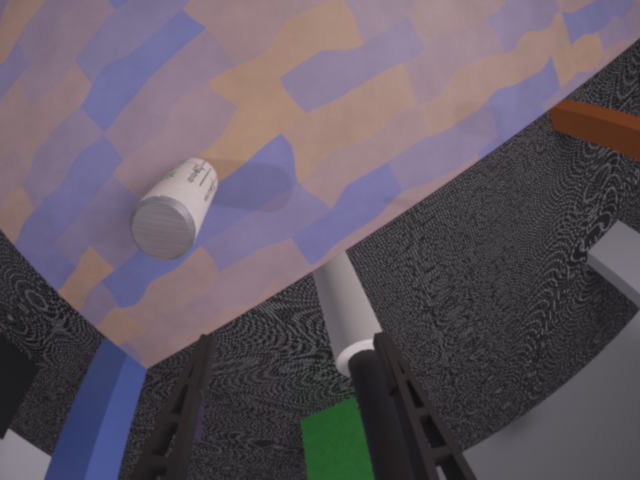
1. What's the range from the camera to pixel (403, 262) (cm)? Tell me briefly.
Somewhere near 158 centimeters.
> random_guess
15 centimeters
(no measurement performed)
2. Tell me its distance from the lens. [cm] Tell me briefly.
About 158 centimeters from the camera.
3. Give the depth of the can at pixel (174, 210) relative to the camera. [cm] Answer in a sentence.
It's 20 centimeters away.
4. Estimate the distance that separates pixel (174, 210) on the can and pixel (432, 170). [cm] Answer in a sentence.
I get 30 centimeters.
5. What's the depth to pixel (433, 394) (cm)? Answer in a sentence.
Pixel (433, 394) sits about 226 centimeters away.
